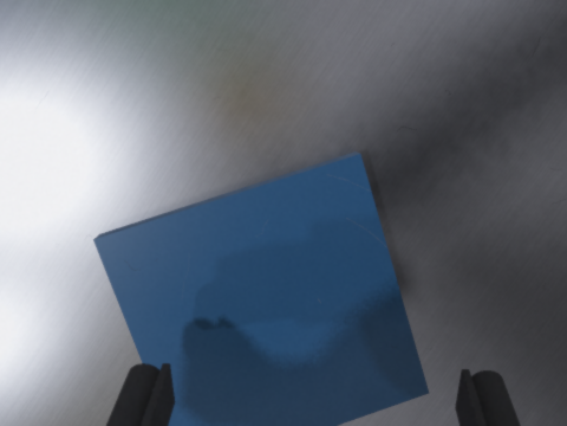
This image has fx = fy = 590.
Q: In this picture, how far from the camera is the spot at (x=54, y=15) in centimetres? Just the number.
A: 16.1
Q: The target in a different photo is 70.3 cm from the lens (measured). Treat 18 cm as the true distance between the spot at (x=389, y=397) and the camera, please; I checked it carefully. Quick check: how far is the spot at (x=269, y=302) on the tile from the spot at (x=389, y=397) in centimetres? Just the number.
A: 4.8
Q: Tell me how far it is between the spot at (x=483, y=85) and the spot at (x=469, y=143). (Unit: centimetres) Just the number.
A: 1.7
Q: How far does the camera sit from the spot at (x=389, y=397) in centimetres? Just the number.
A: 18
